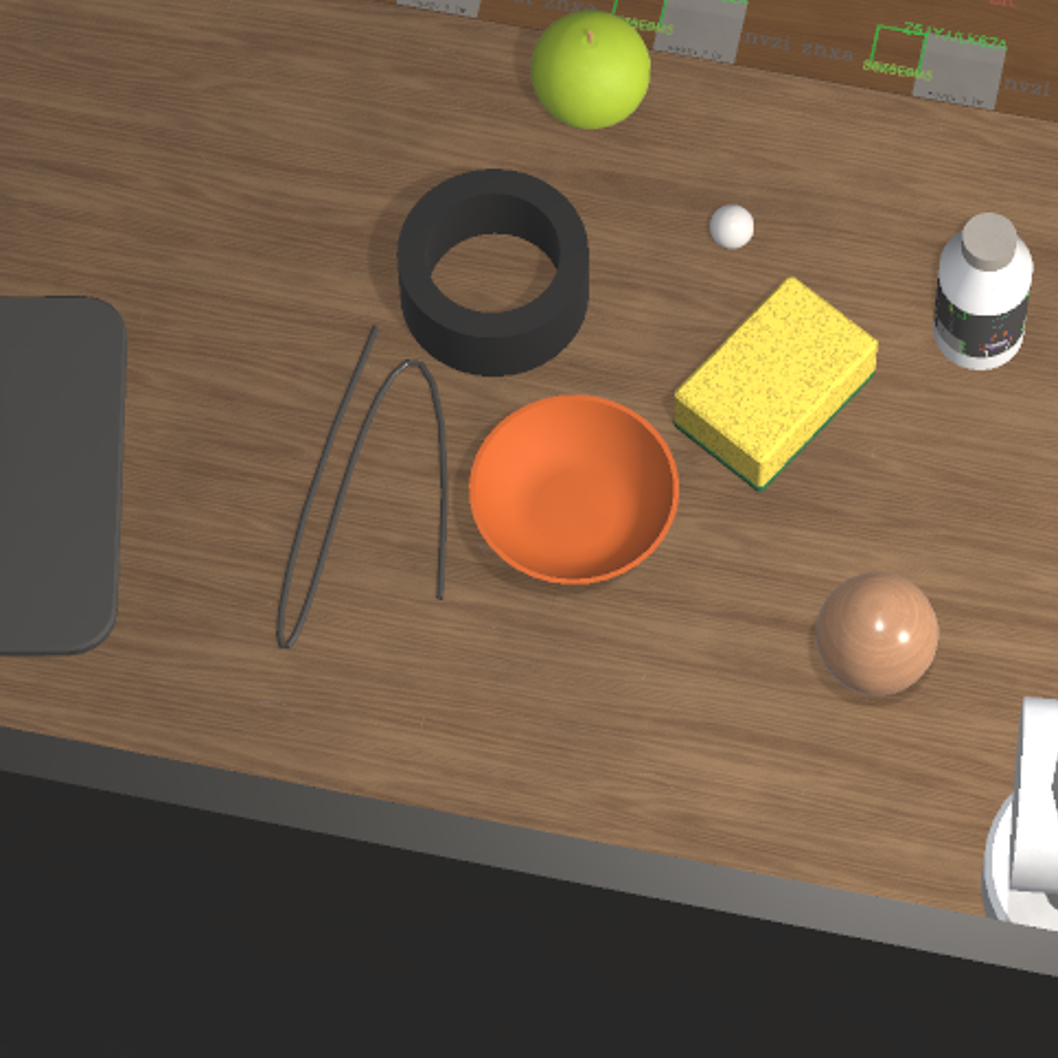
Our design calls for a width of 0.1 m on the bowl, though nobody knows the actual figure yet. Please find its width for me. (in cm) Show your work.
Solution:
Depth ≈ 303.8 cm
Edge pixels: (469, 489), (677, 489)
Size in pixels = 677 − 469 = 208 px
Focal length ≈ 5490 px
True size = depth × size in pixels / focal length = 303.8 × 208 / 5490 = 11.5 cm
